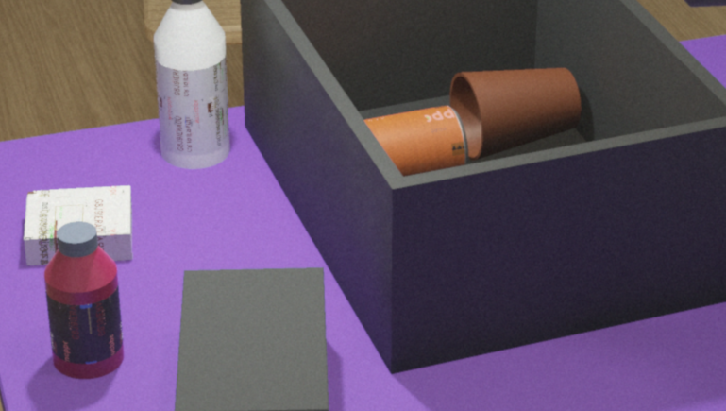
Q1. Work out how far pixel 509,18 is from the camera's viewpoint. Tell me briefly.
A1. The range from the camera to pixel 509,18 is 6.2 feet.

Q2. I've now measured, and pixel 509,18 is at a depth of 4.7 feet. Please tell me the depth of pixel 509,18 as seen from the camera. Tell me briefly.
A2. Seen from the camera, pixel 509,18 lies at a depth of 4.7 feet.

